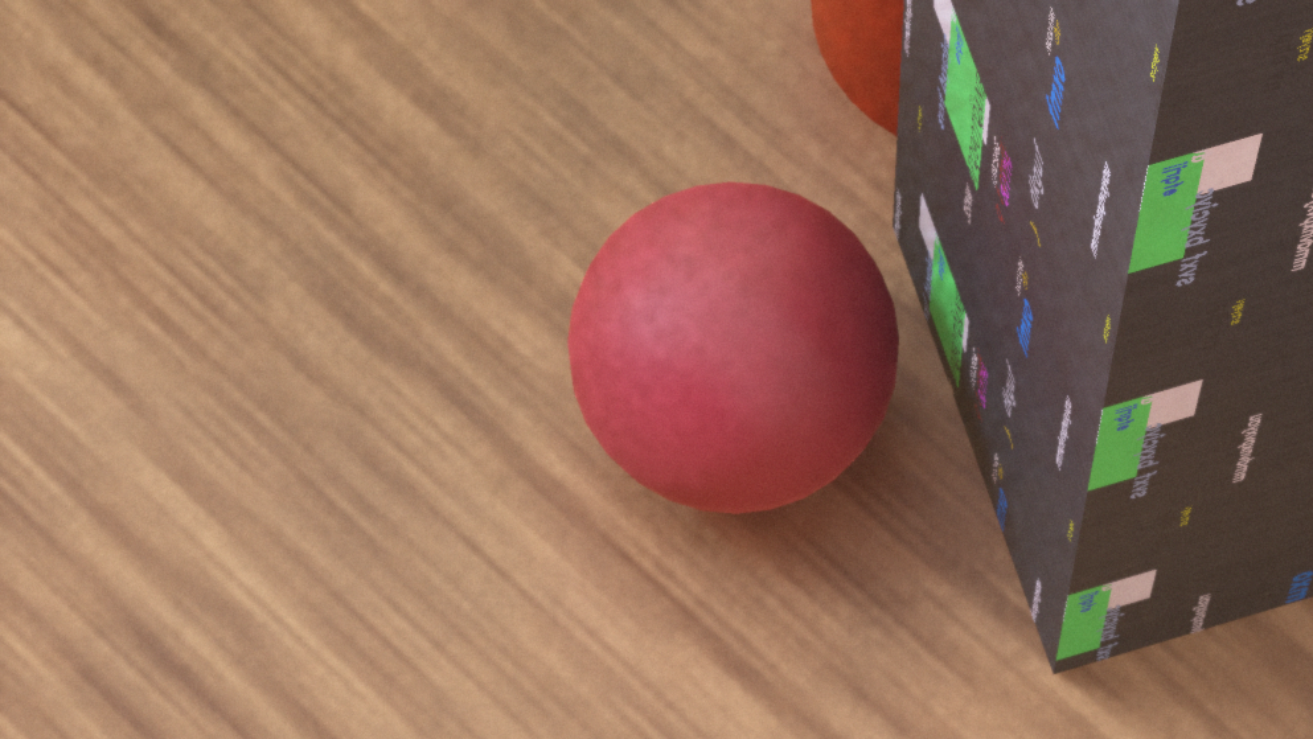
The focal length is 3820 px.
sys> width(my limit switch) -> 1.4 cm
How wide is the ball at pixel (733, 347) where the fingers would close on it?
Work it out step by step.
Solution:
Depth ≈ 45.2 cm
Opposite edges: (572, 367), (897, 327)
Size in the image = √((897 − 572)² + (367 − 327)²) = 327 px
True size = depth × size in the image ÷ focal length = 45.2 × 327 ÷ 3820 = 3.9 cm
